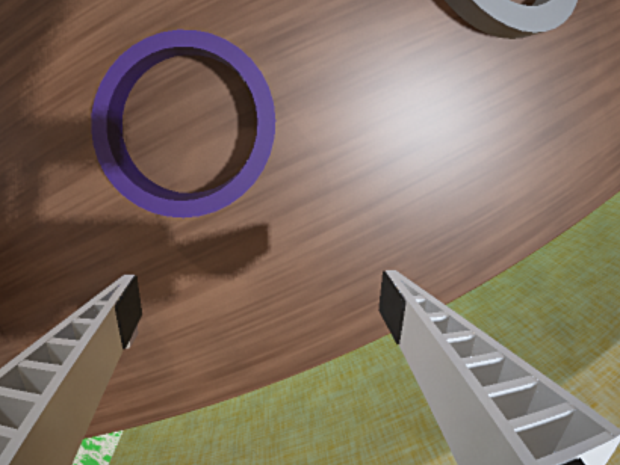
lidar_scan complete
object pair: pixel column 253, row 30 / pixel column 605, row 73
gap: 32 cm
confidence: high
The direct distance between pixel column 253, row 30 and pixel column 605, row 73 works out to 32 cm.
